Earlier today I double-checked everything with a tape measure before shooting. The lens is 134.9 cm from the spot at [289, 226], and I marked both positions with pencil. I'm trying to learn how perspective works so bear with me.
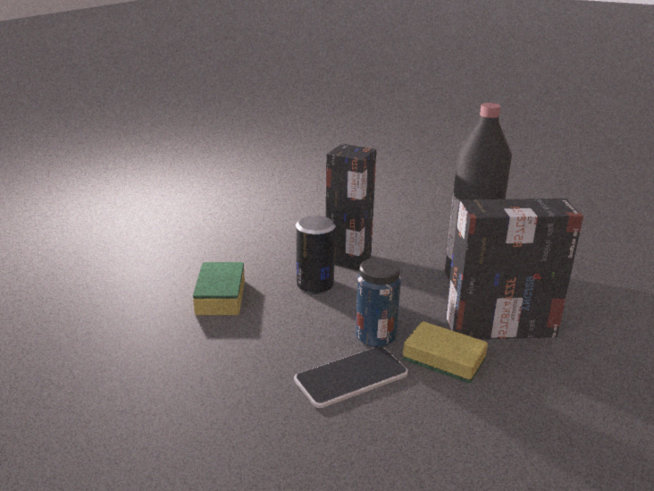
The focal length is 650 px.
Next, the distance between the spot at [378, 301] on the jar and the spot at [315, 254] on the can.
~17.7 cm
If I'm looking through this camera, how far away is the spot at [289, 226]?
134.9 cm
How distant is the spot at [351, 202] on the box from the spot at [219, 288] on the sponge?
~27.4 cm
